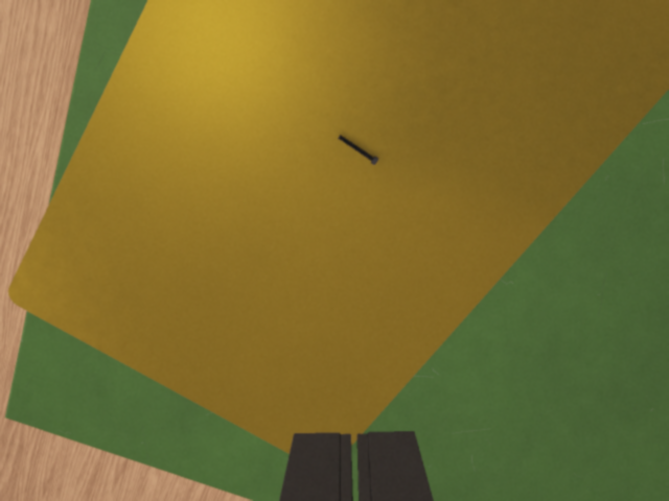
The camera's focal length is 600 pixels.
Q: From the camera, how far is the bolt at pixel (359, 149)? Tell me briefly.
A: 319 millimeters, roughly.
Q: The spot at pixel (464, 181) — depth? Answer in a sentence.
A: It's roughly 327 millimeters from the lens.
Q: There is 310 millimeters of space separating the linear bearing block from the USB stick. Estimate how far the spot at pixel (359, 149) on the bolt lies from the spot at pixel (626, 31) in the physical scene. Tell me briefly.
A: ~141 millimeters
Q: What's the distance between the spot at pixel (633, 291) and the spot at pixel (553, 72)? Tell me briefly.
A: roughly 137 millimeters
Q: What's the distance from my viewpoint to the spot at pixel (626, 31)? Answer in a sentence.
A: Its depth is about 292 millimeters.
